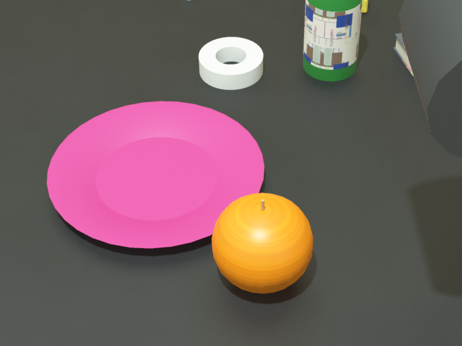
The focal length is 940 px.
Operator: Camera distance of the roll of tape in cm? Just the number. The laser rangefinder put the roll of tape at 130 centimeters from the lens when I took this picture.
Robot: 130
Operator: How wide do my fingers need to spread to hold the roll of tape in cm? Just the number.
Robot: 8.9
